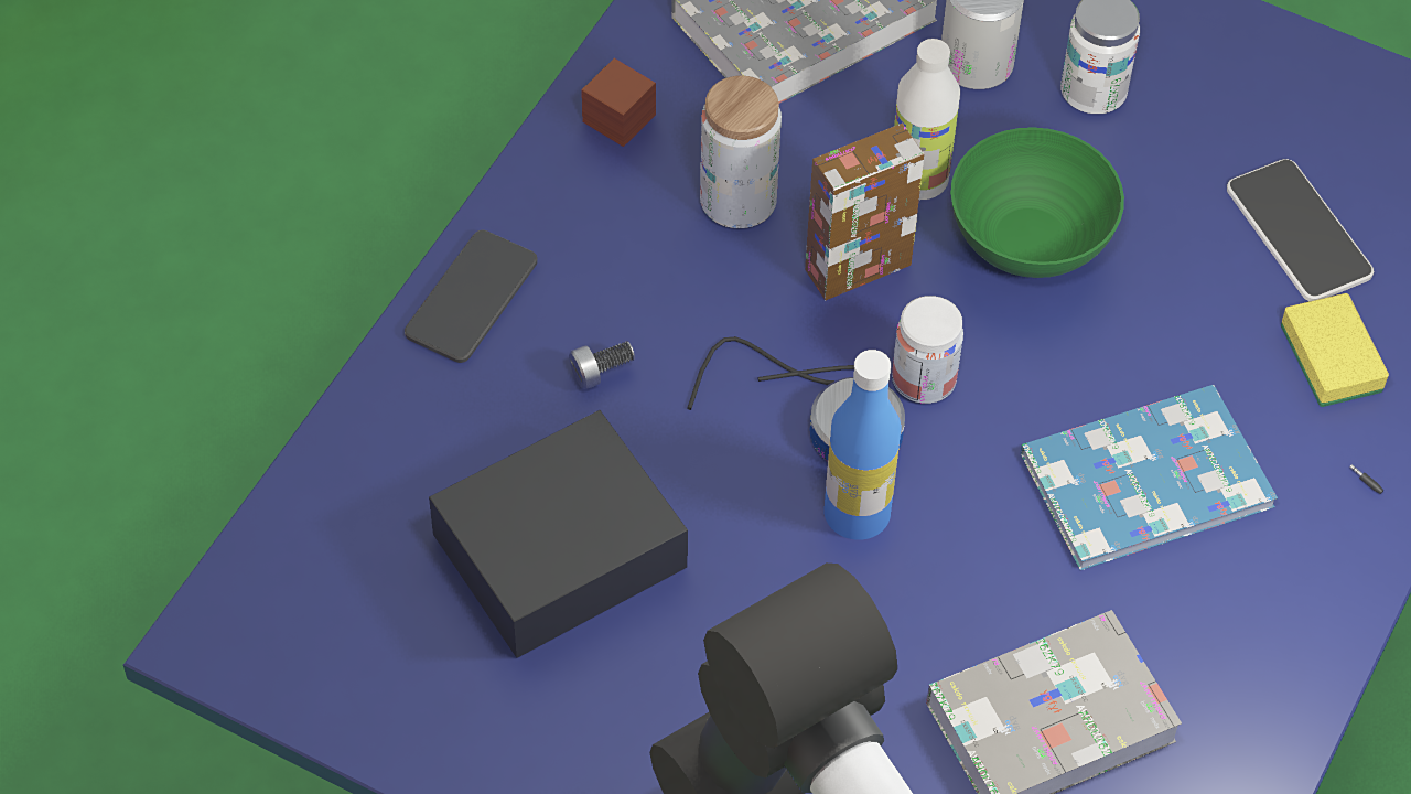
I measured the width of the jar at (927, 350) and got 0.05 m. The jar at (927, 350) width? For the jar at (927, 350), the width is 0.05 m.
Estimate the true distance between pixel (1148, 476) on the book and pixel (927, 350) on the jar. In the real scene, pixel (1148, 476) on the book and pixel (927, 350) on the jar are separated by 0.2 m, point to point.
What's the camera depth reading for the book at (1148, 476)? The depth of the book at (1148, 476) is 2.38 m.
